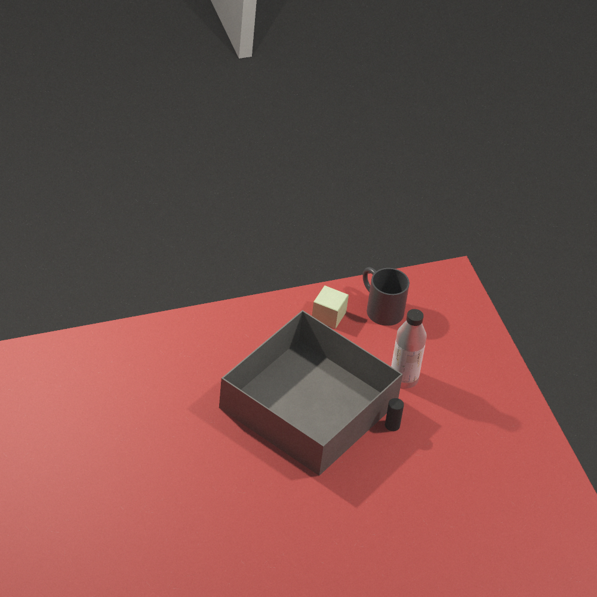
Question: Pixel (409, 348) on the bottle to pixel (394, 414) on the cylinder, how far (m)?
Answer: 0.13m

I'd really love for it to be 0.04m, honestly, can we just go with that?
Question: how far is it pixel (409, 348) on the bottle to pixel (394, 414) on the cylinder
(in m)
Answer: 0.13m

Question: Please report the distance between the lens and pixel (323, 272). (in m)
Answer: 4.96m

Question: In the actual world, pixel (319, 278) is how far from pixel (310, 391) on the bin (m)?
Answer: 1.28m

